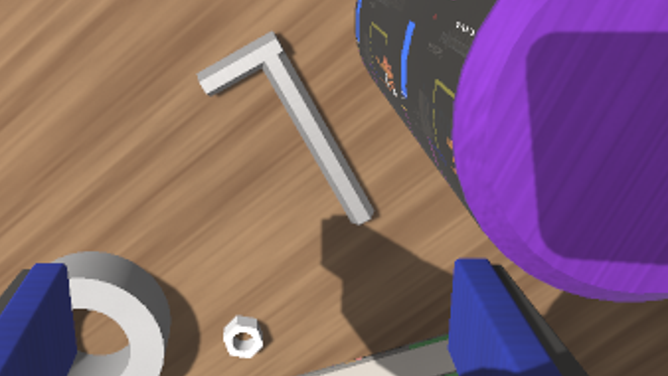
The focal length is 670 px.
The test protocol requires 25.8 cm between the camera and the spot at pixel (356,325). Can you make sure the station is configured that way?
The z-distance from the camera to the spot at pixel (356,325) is 26 cm.
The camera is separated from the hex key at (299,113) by 21.8 cm.
